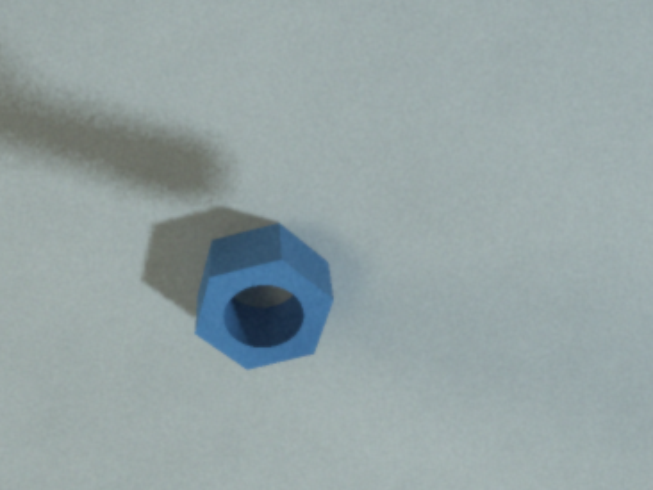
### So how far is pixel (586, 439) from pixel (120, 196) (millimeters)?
~134 mm

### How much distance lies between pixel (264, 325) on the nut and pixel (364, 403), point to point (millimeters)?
~39 mm

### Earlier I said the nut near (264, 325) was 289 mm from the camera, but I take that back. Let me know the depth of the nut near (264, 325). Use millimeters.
~188 mm

